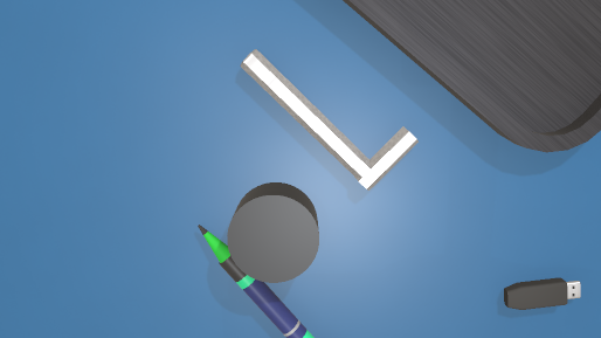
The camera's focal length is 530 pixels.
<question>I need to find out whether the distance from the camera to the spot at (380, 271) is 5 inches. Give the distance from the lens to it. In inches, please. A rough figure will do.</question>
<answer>approximately 9 inches</answer>
